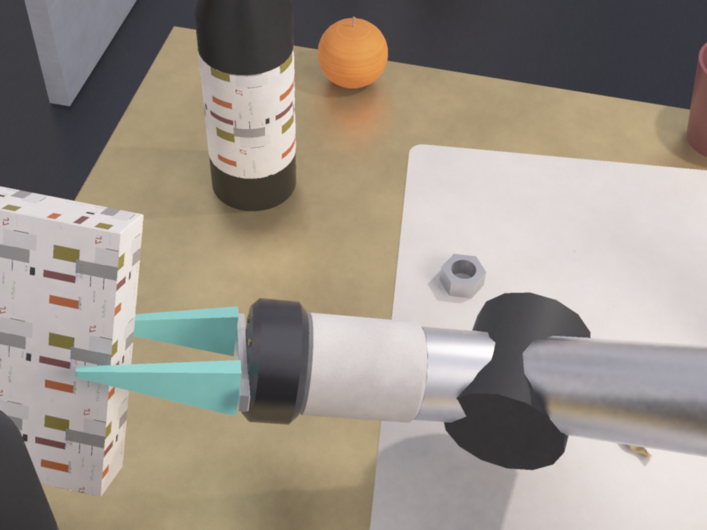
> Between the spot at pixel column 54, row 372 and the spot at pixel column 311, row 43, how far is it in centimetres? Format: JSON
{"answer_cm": 171.3}
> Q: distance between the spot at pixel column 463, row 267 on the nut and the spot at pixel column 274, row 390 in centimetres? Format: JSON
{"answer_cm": 28.8}
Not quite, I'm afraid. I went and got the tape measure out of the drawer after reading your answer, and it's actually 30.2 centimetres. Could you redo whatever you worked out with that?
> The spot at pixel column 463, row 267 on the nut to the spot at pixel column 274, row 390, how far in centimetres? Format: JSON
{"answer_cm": 30.2}
